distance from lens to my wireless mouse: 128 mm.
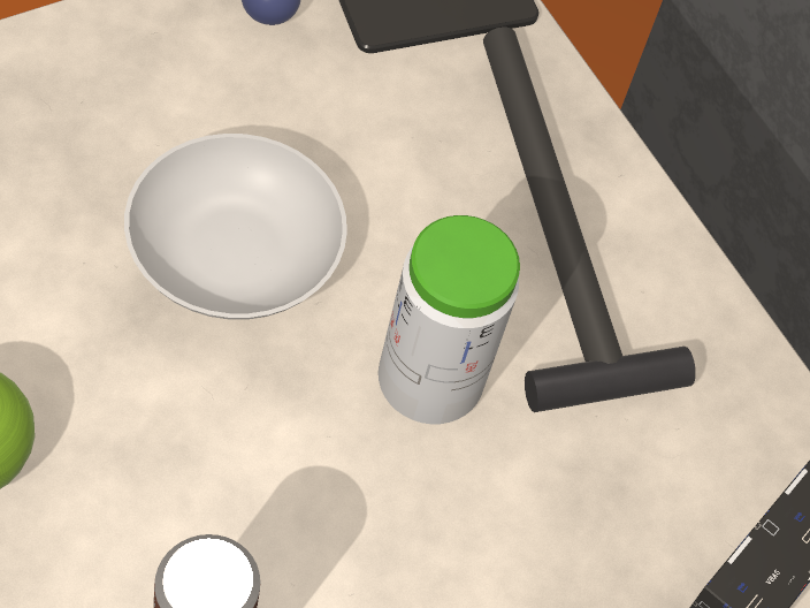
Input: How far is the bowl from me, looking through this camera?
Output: Around 1161 mm.
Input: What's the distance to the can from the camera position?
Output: Around 885 mm.
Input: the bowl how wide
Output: Around 140 mm.
